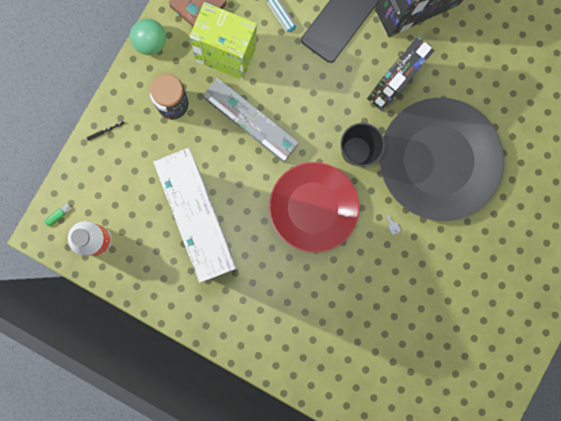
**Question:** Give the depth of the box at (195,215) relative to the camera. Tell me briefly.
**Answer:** 46 inches or so.

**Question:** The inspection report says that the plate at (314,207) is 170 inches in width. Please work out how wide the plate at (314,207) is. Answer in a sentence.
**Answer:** I think there's been a mix-up: it looks like 6.4 inches, not 170 inches.

